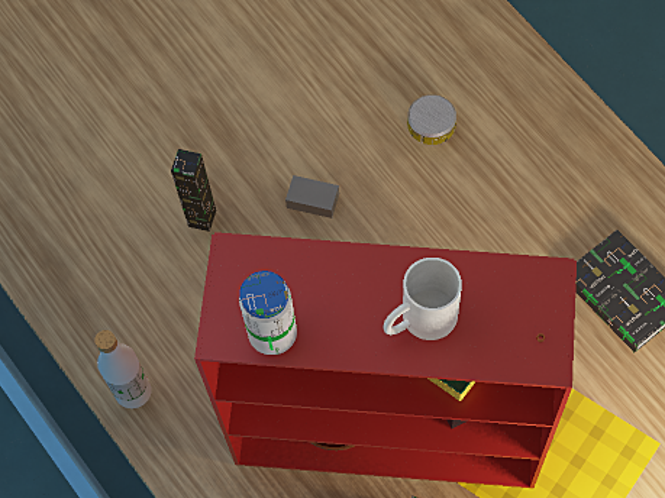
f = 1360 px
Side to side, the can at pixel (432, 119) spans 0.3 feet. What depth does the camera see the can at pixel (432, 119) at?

8.5 feet

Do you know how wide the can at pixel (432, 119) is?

0.3 feet

